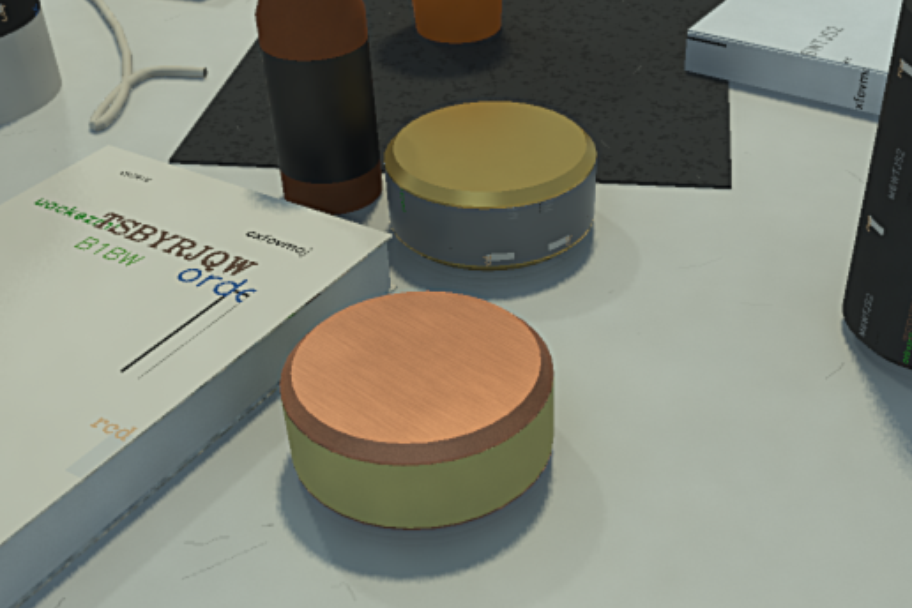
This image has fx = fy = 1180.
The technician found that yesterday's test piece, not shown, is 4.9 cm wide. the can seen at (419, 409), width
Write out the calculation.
Depth ≈ 35.3 cm
Edge pixels: (283, 410), (552, 410)
Size in pixels = 552 - 283 = 269 px
Actual size = depth · size in pixels / focal length = 35.3 · 269 / 1180 = 8.0 cm
